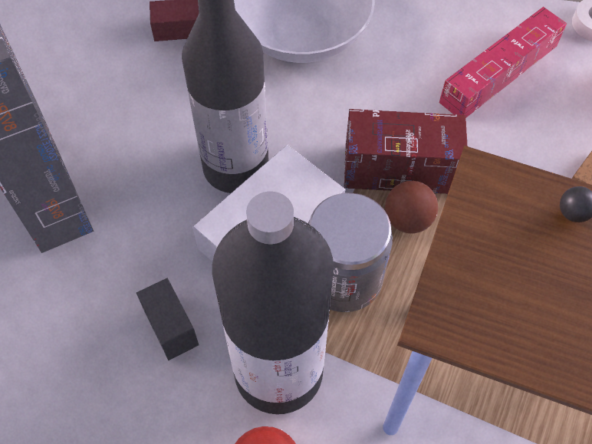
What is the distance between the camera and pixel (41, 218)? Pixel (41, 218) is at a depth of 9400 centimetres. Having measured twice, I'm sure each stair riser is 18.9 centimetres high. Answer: Roughly 76.2 centimetres. The 9400 centimetres figure must have the wrong number or unit.
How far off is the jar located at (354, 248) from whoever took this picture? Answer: 68.9 centimetres
